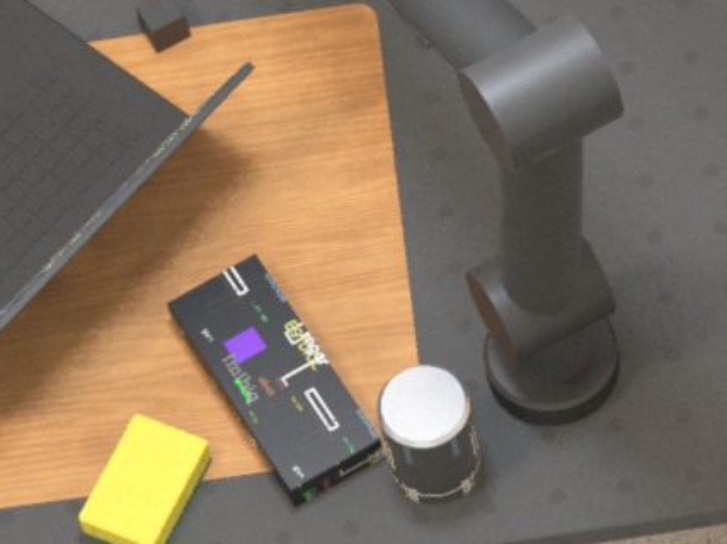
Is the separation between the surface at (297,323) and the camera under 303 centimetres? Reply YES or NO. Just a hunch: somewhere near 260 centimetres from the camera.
NO
